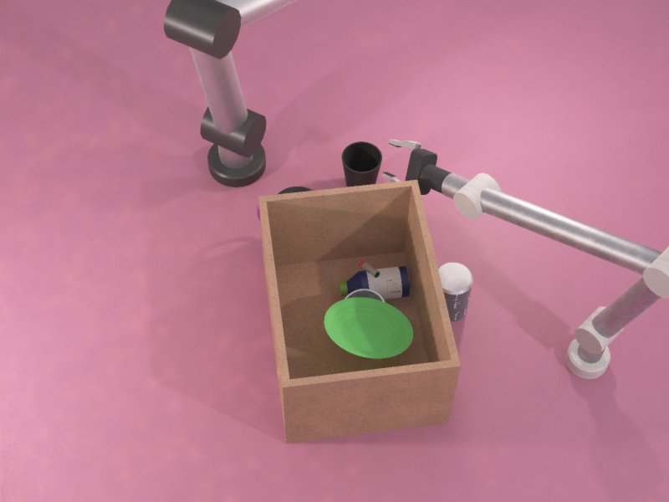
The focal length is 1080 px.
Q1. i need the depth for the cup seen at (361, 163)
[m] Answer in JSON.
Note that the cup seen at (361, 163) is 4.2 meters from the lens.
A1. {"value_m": 4.2}

